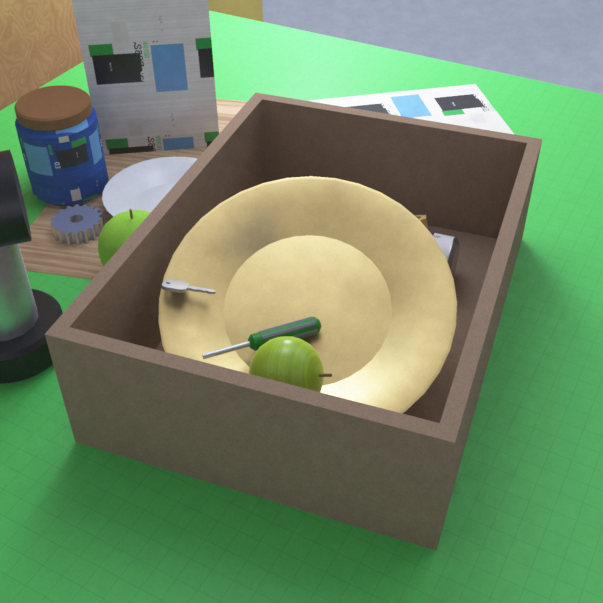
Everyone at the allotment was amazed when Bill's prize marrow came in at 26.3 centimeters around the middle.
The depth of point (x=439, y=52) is 314.7 centimeters.
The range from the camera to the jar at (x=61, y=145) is 88.7 centimeters.
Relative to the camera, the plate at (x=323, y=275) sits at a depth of 71.6 centimeters.
